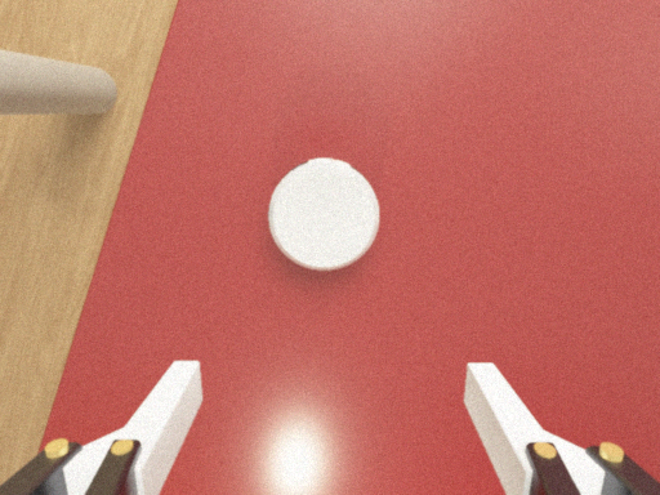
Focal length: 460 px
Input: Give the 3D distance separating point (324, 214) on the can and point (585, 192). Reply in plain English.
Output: Straight-line distance, point (324, 214) on the can to point (585, 192): 22.1cm.
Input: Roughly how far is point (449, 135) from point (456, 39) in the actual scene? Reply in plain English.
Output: A straight line from point (449, 135) to point (456, 39) would be 7.1cm long.
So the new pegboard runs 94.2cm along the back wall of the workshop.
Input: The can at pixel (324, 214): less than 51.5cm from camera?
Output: yes
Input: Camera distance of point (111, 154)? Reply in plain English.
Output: Measured from the camera, point (111, 154) is 96.4cm away.
